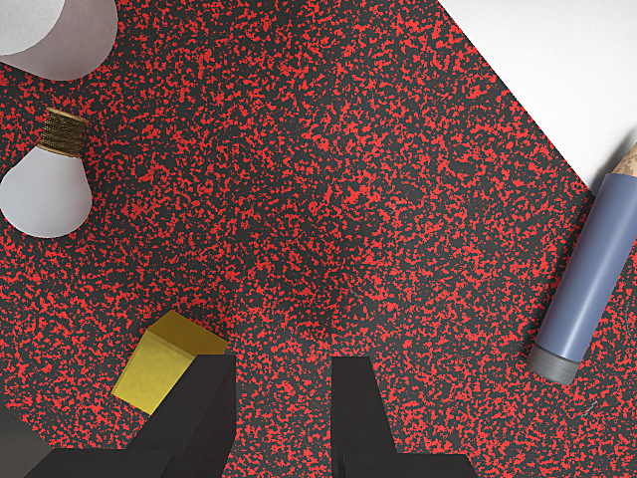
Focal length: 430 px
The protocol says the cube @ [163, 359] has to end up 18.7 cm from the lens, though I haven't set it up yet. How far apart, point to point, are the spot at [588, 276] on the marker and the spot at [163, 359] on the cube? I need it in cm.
15.2 centimeters
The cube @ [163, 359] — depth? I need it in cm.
14.7 centimeters
